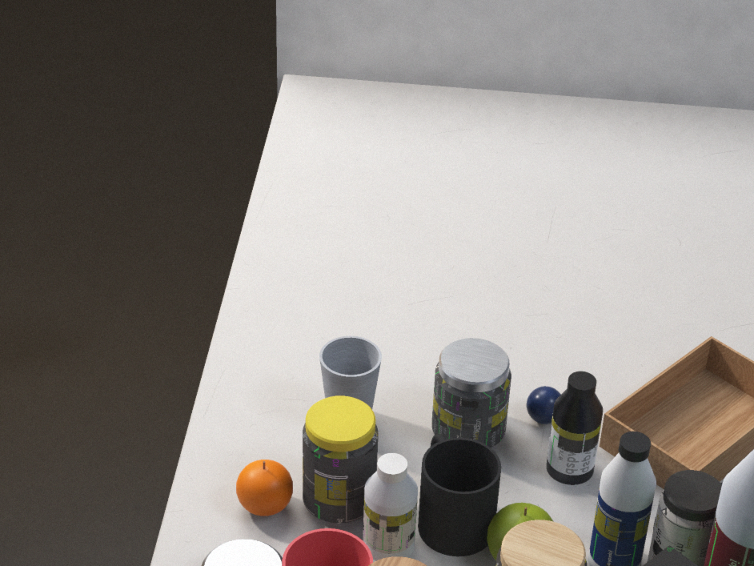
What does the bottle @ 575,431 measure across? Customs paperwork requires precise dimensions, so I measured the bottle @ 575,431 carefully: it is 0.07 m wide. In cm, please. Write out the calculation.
Real size = 7.0 cm (your figure)
Answer: 7.0 cm
